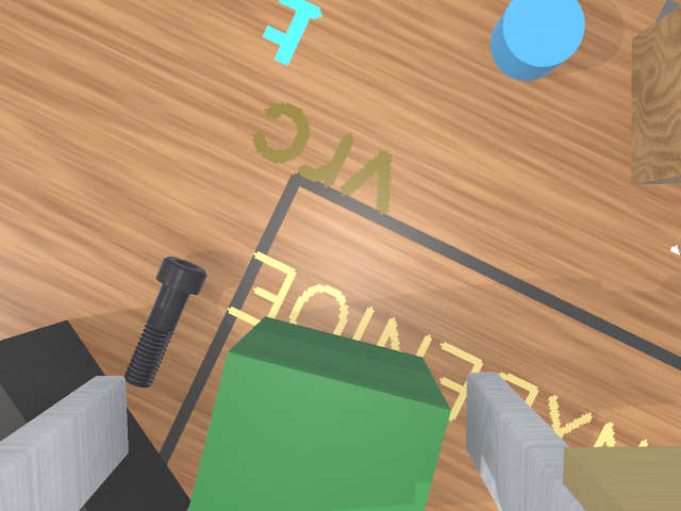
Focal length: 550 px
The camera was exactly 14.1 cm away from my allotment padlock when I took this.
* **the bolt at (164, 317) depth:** 14.6 cm
